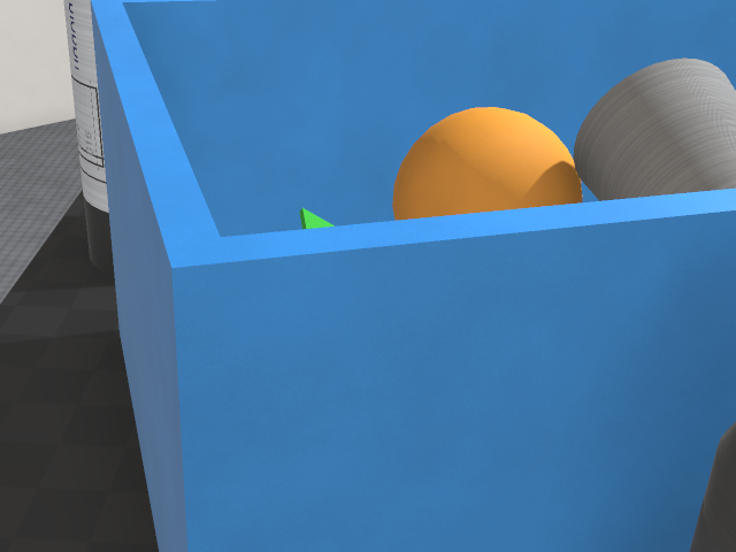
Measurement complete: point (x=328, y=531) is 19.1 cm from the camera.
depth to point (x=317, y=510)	18.8 cm.
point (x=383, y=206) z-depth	37.7 cm.
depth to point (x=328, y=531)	19.1 cm.
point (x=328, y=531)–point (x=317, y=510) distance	0.6 cm.
